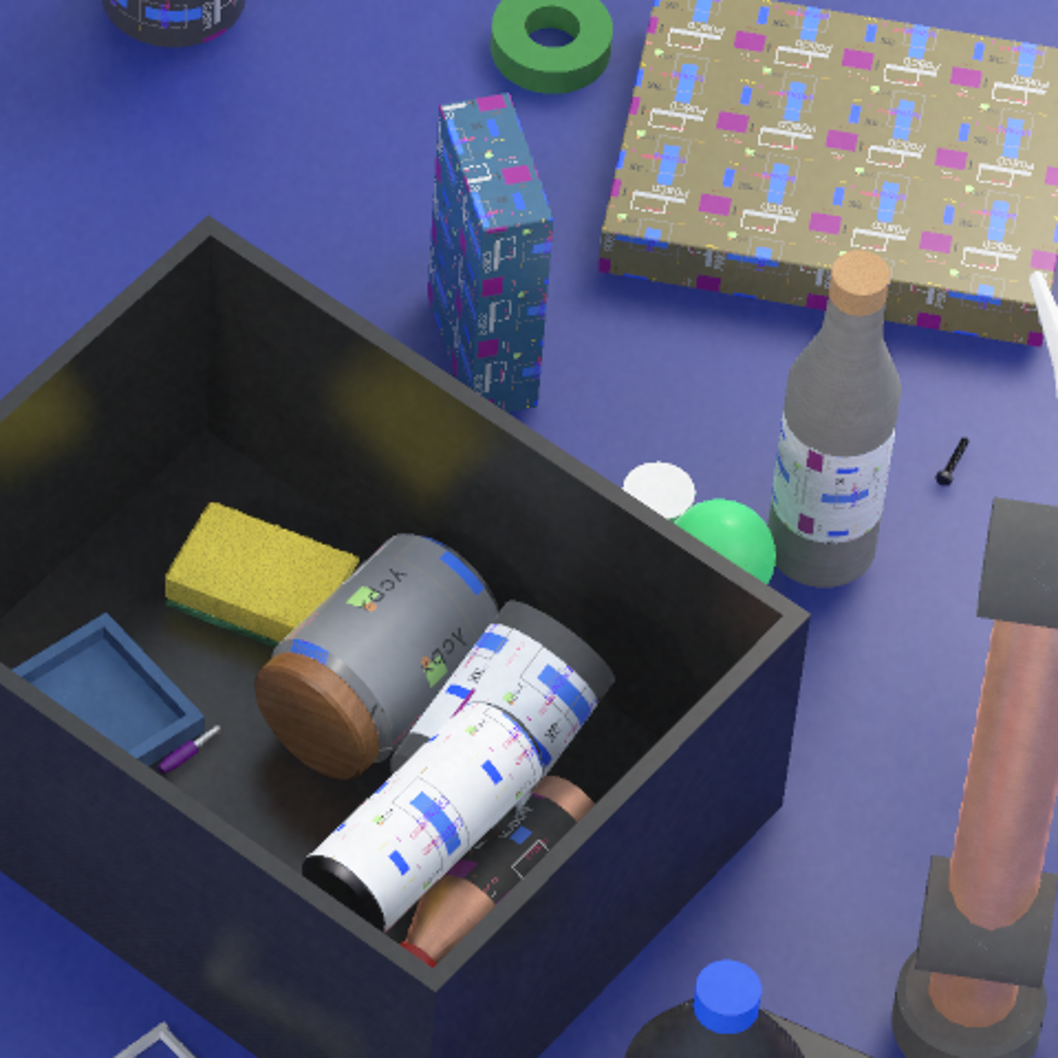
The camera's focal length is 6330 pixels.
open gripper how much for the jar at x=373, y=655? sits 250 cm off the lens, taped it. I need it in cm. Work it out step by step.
Distance from the camera ≈ 250.0 cm, as given
Opposite edges: (324, 602), (428, 706)
Span in the image = √((428 - 324)² + (706 - 602)²) = 147 px
True span = distance from the camera × span in the image / focal length = 250.0 × 147 / 6330 = 5.8 cm
